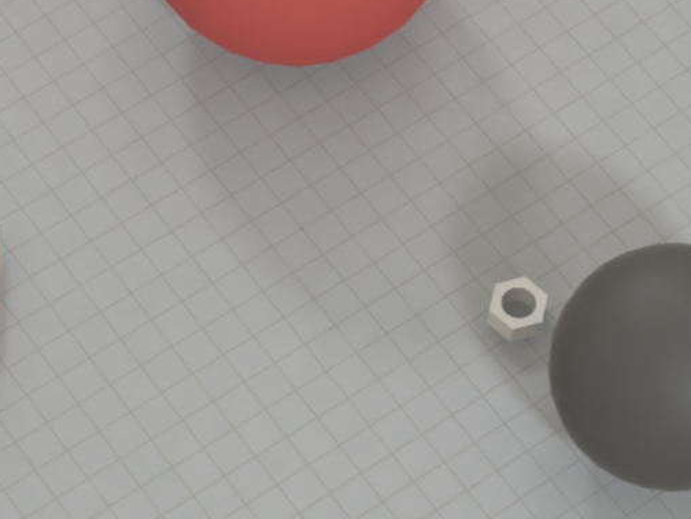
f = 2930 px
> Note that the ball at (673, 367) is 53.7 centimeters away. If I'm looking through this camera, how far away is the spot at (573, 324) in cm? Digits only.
55
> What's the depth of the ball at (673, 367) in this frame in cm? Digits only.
53.7
